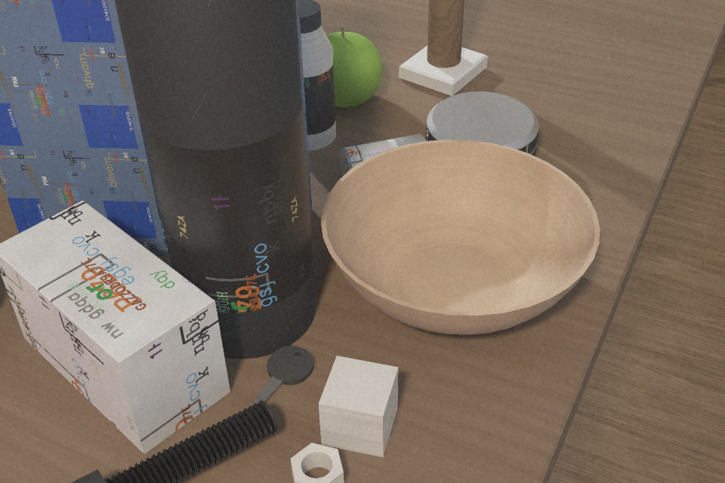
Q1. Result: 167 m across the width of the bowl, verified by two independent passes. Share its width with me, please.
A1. About 167 mm, going by the photo. Is 167 m a typo?

